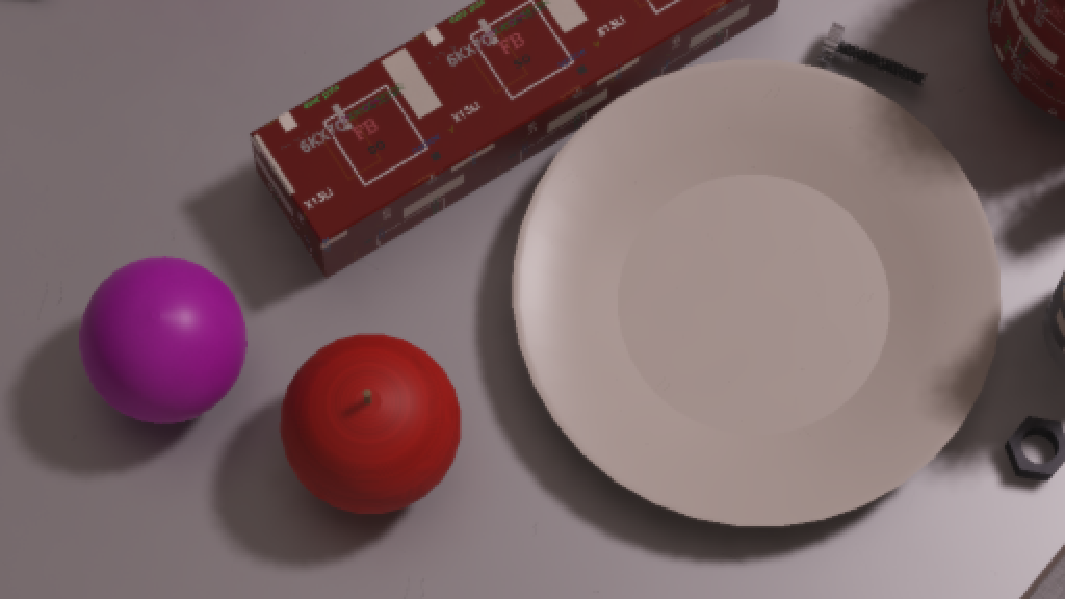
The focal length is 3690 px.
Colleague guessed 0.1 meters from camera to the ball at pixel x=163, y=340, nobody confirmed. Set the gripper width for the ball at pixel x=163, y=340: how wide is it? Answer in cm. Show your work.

Depth ≈ 123.5 cm
Edge pixels: (103, 281), (221, 398)
Span in pixels = √((221 − 103)² + (398 − 281)²) = 166 px
True span = depth × span in pixels / focal length = 123.5 × 166 / 3690 = 5.6 cm
